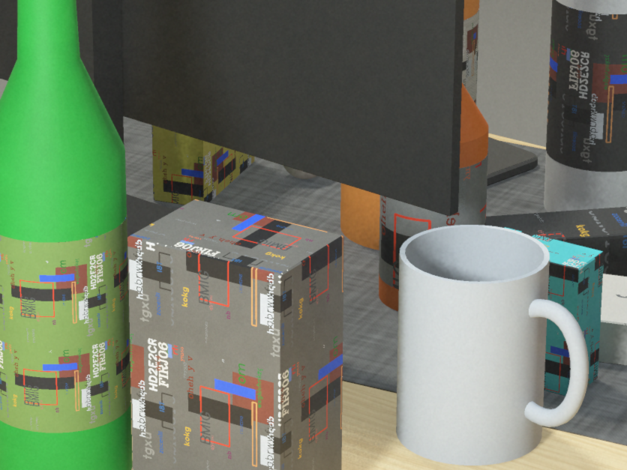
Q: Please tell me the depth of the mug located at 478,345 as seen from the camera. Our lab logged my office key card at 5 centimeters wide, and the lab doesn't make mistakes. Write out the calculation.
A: Real size ≈ 10.8 cm
Edges: (397, 343), (586, 347)
Size in pixels = √((586 - 397)² + (347 - 343)²) = 189 px
Focal length ≈ 2820 px
Depth = focal length × real size / size in pixels = 2820 × 10.8 / 189 = 161.1 cm
